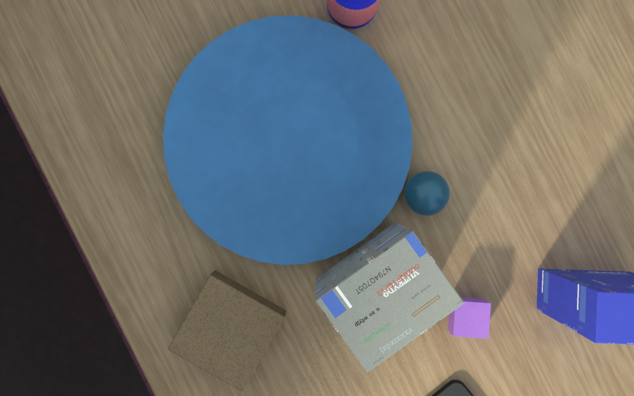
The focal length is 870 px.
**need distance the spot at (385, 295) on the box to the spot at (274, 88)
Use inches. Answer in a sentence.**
A straight line from the spot at (385, 295) on the box to the spot at (274, 88) would be 10.1 inches long.

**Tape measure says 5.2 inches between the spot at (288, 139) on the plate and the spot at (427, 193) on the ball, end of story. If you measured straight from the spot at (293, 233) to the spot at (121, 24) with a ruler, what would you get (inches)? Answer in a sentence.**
Taking depth into account, the spot at (293, 233) and the spot at (121, 24) are 9.5 inches apart.

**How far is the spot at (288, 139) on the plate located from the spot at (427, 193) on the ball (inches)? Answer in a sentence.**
Measured in 3D, the distance from the spot at (288, 139) on the plate to the spot at (427, 193) on the ball is 5.2 inches.

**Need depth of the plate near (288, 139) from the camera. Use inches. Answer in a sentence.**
The plate near (288, 139) sits 30.2 inches from the camera.

